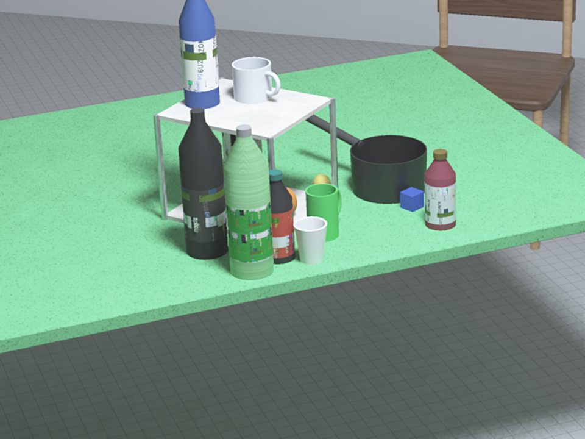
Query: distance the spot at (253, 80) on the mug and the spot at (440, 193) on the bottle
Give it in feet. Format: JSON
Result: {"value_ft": 1.5}
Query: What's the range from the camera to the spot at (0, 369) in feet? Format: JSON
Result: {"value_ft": 14}
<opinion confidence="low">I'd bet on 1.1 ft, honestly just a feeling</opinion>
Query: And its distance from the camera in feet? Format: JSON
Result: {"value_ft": 14}
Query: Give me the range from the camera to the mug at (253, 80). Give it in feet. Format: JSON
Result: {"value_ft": 11.4}
